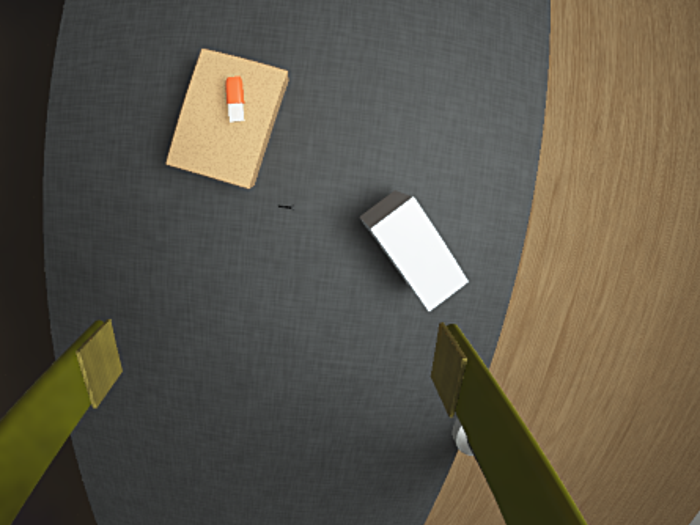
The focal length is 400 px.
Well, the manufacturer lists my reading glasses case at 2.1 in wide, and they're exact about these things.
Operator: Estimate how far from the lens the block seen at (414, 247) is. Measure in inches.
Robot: 13.6
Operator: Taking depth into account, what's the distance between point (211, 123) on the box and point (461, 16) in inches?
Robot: 11.2
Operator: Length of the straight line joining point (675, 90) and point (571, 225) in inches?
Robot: 35.1
